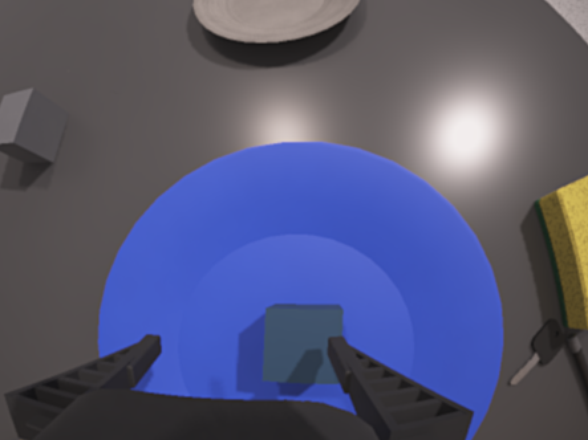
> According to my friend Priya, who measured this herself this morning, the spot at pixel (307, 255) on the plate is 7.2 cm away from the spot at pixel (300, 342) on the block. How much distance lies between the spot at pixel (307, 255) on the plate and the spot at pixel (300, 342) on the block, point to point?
The answer is 7.2 cm.
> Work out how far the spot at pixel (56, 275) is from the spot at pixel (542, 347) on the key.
Straight line: 45.2 cm.
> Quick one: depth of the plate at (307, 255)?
That's 23.5 cm.
